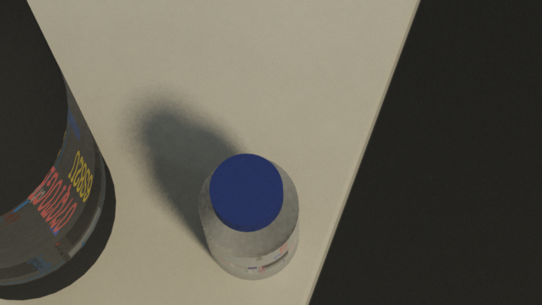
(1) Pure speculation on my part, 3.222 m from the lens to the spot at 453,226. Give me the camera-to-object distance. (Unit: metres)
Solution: The range from the camera to the spot at 453,226 is 1.543 m.
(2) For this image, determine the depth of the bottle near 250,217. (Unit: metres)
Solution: In camera coordinates, the bottle near 250,217 has a depth of 0.635 m.
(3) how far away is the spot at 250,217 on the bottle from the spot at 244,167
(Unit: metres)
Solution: Taking depth into account, the spot at 250,217 on the bottle and the spot at 244,167 are 0.021 m apart.
